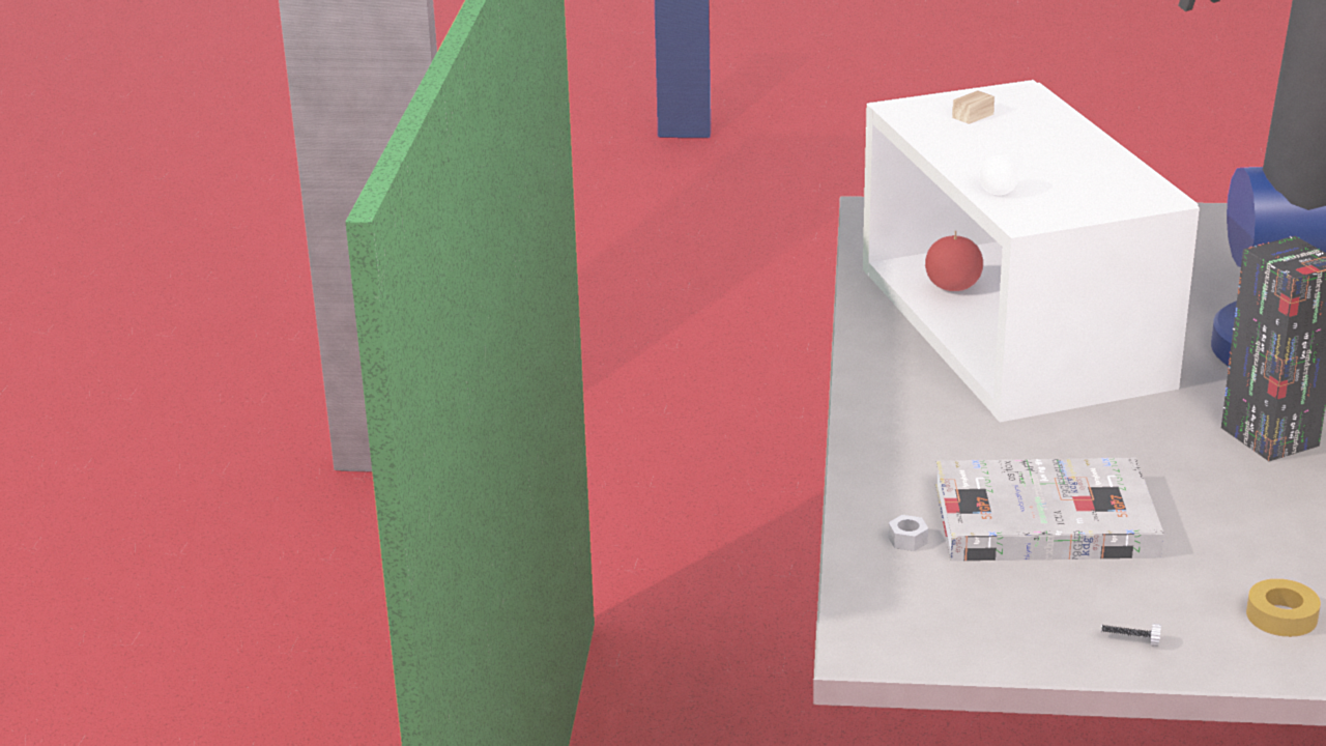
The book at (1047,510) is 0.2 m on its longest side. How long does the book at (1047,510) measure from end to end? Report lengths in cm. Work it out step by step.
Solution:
True size ≈ 20.0 cm, as given
No estimate is needed, so the answer is 20.0 cm.
